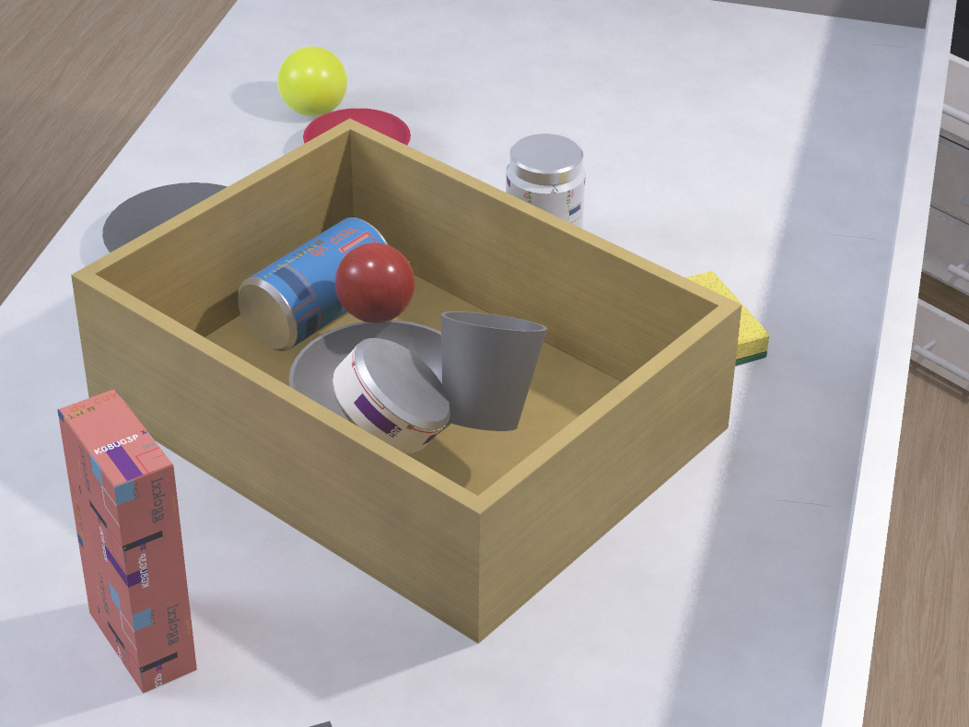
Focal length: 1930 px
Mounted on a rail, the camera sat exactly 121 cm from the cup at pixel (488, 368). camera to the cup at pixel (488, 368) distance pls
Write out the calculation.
Distance = 121.0 cm, as given
Answer: 121.0 cm
